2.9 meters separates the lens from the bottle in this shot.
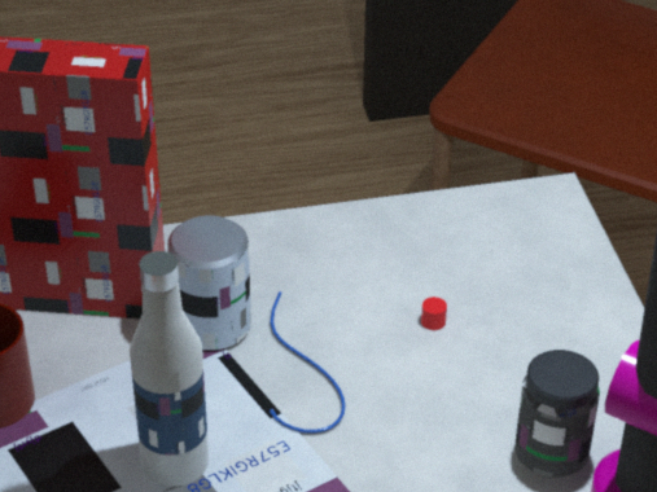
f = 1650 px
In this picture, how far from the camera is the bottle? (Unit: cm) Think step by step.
Depth = 290.0 cm (your figure)
Answer: 290.0 cm
